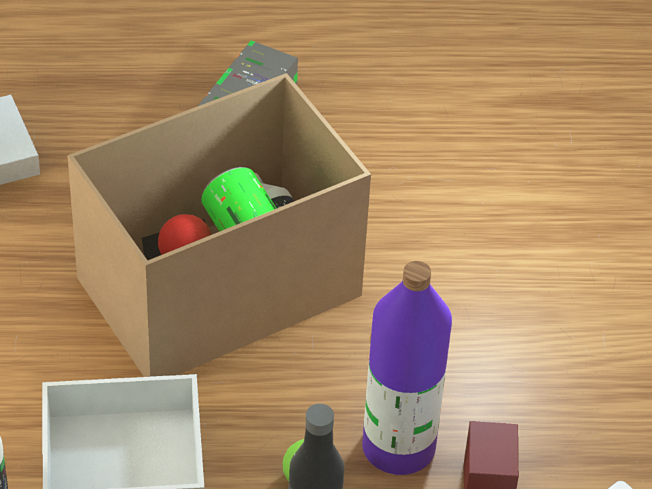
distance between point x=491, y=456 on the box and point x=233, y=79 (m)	0.69
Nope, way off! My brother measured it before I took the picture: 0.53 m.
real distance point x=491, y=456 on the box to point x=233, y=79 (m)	0.53
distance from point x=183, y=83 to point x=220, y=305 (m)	0.38
